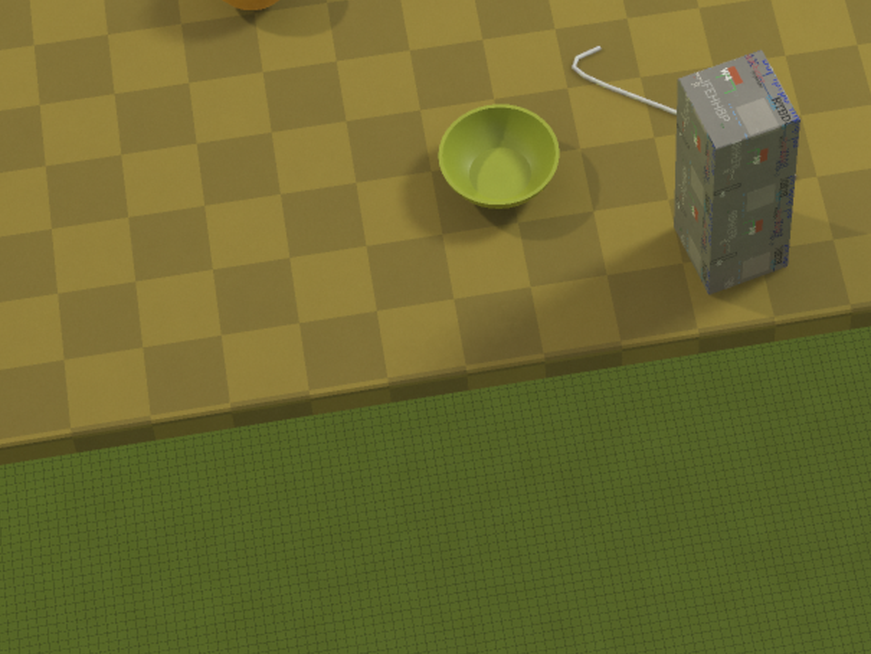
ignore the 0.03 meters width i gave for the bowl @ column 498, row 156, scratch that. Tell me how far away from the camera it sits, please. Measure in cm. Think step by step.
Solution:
Physical size ≈ 9.3 cm
Edge pixels: (439, 156), (557, 156)
Size in the image = 557 - 439 = 118 px
Focal length ≈ 3020 px
Distance = focal length × physical size / size in the image = 3020 × 9.3 / 118 = 238.0 cm
